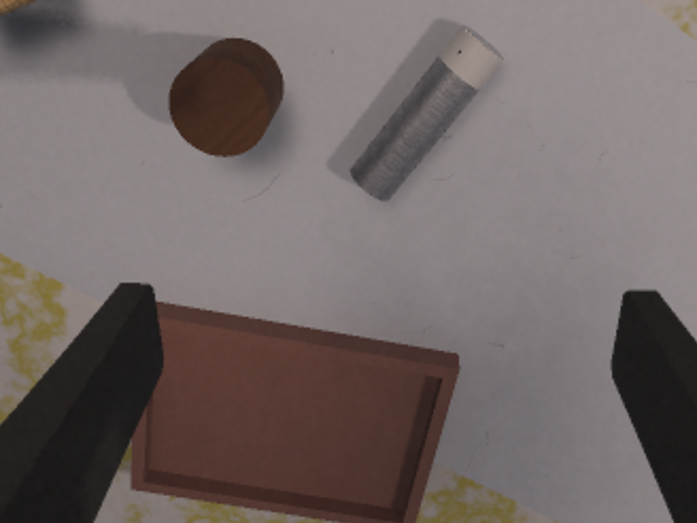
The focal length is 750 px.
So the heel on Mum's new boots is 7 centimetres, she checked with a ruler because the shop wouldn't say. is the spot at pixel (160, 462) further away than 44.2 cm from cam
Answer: No.
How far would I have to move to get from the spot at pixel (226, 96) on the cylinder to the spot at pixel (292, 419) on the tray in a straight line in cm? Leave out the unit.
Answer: 15.7
